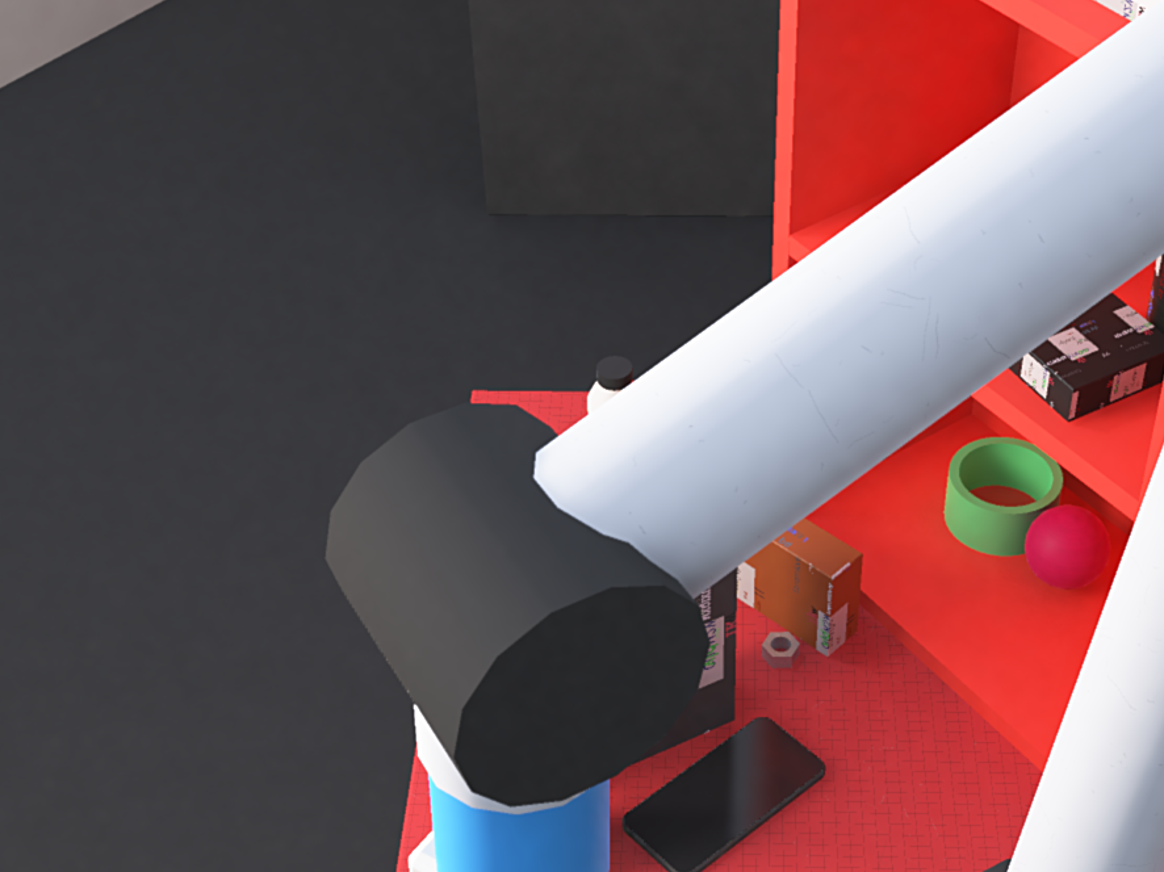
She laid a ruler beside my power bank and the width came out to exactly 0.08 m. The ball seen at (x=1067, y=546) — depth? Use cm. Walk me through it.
Actual size ≈ 6.4 cm
Opposite edges: (1025, 547), (1109, 547)
Size in the image = 1109 - 1025 = 84 px
Focal length ≈ 1960 px
Depth = focal length · actual size / size in the image = 1960 · 6.4 / 84 = 149.3 cm
